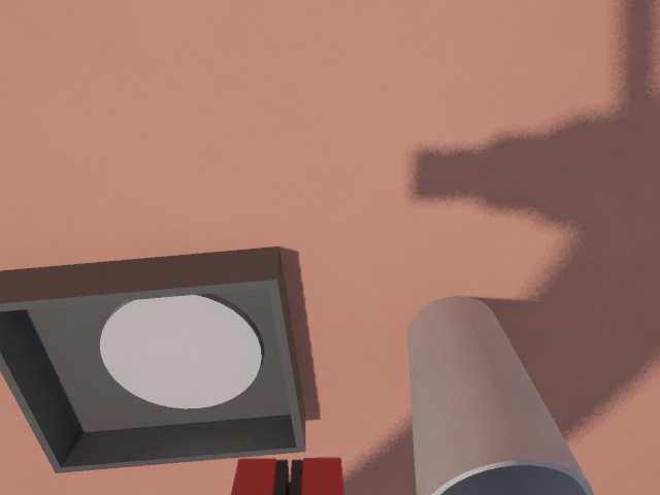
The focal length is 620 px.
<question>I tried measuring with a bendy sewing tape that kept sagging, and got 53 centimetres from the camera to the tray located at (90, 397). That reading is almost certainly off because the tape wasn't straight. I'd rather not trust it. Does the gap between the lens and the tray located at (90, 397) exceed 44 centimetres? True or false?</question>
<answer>False.</answer>
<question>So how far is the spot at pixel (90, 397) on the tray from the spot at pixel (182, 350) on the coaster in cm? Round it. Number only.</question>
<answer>7</answer>
